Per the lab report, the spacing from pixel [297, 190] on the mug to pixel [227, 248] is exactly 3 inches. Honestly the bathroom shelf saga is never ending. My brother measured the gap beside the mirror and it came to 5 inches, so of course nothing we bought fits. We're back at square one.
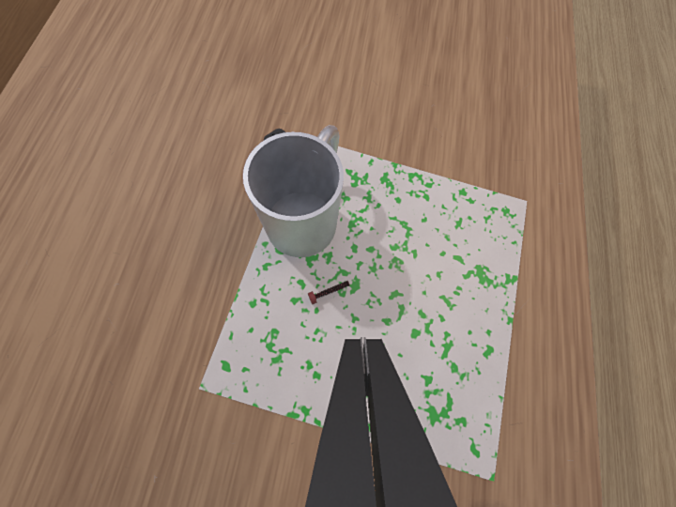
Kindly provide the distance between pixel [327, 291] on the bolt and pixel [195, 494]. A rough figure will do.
roughly 6 inches

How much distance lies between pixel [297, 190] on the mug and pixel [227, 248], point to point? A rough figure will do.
3 inches

